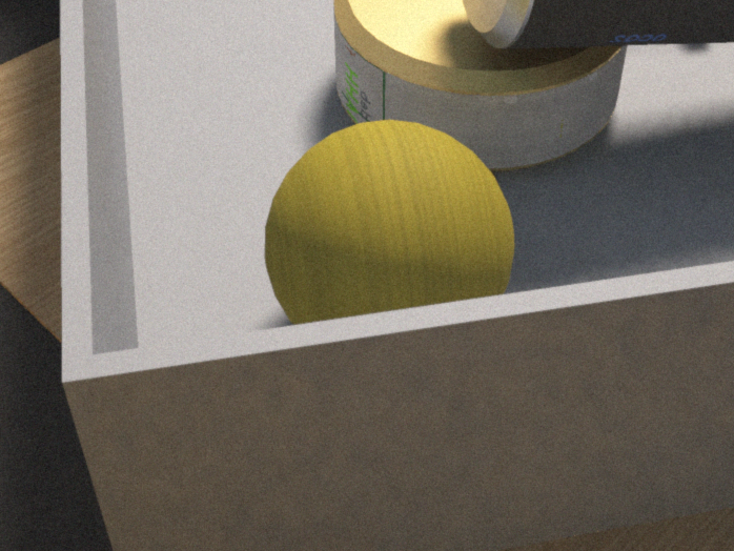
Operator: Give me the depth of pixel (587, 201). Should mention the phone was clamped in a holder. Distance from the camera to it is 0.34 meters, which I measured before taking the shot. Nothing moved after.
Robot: 0.34 meters
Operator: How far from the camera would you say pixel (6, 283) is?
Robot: 0.323 meters
